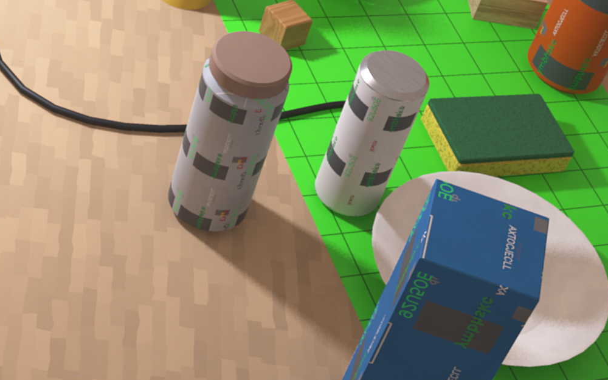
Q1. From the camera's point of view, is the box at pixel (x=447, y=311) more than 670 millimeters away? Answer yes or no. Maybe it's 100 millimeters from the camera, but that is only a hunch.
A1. yes

